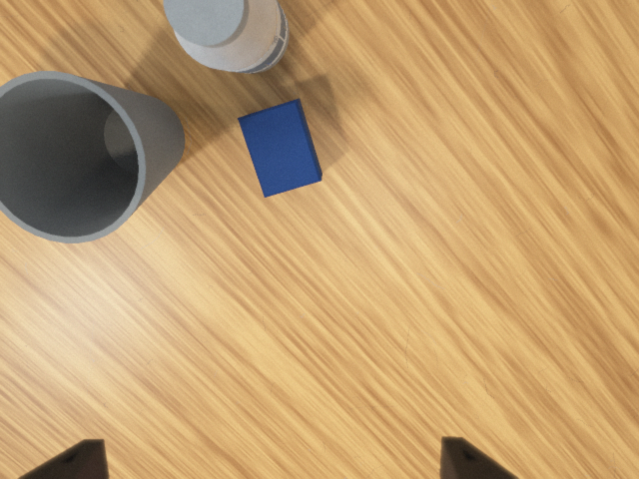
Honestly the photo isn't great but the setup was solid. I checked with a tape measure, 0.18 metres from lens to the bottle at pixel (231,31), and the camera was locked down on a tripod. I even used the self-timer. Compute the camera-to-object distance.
It's 0.18 metres away.

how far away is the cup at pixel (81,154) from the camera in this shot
That's 0.271 metres.

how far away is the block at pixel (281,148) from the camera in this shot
Depth: 0.27 metres.

